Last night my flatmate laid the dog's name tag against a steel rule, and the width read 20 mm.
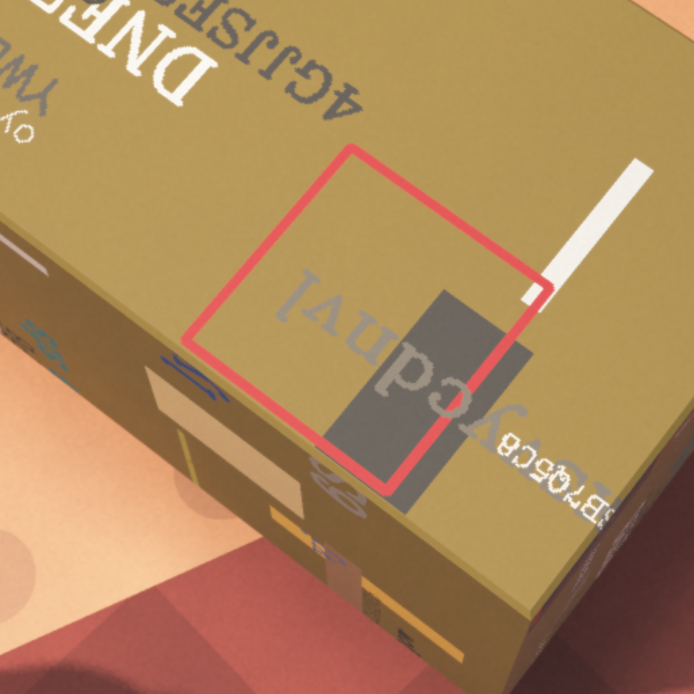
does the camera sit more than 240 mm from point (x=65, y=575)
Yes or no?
Yes
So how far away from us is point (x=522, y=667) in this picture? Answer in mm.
285 mm
